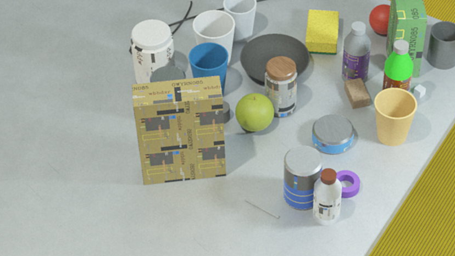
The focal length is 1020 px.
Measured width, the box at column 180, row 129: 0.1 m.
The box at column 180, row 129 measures 0.1 m across.
